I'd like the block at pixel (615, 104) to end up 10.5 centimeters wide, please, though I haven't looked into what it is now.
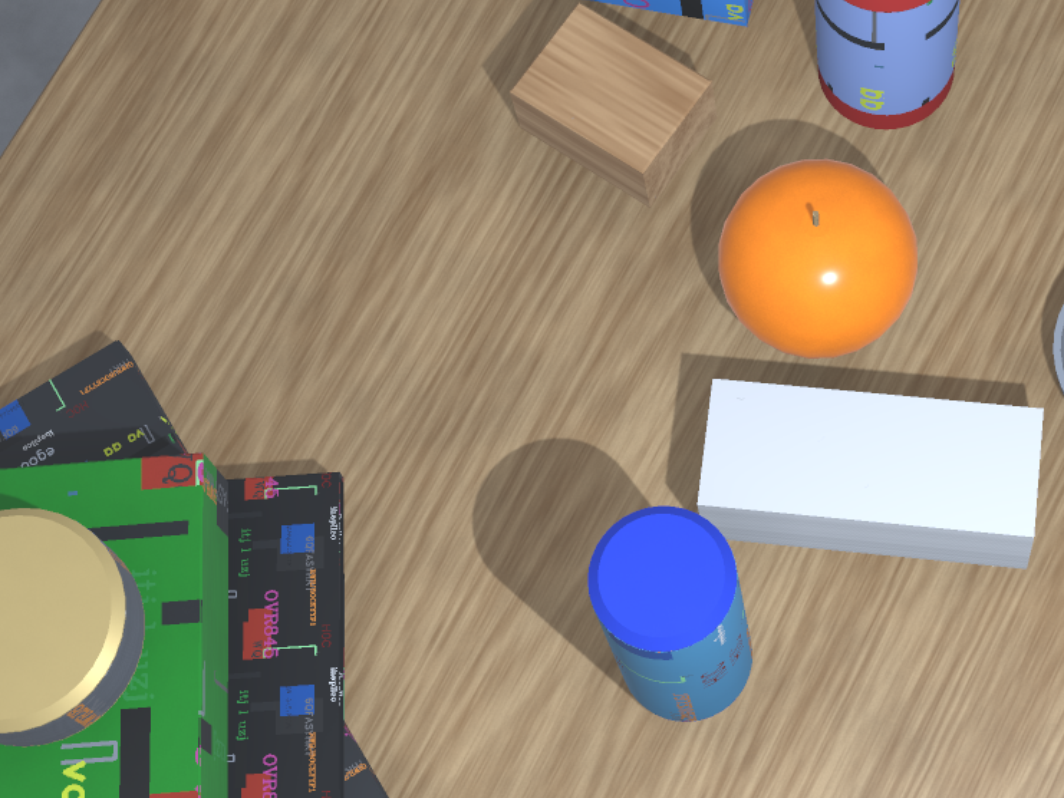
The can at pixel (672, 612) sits 87.1 centimeters from the camera.
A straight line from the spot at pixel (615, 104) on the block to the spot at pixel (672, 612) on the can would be 26.3 centimeters long.
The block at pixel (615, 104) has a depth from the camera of 104.7 centimeters.
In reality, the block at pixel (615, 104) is 7.7 centimeters wide.
